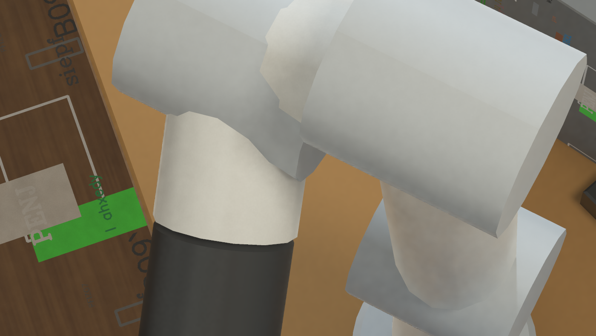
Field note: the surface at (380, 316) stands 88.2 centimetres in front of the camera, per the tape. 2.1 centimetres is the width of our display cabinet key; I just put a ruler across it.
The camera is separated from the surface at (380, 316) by 88.2 centimetres.
